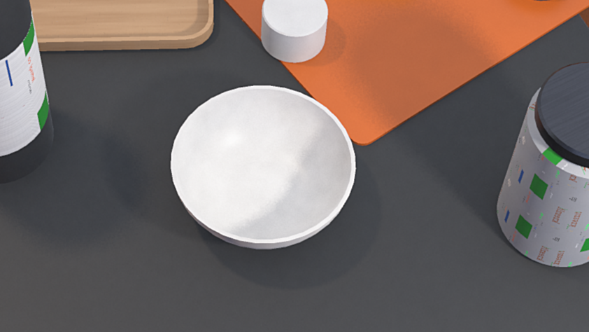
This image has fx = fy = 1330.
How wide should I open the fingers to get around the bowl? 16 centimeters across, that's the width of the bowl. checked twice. 16 centimeters
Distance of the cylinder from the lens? about 126 centimeters
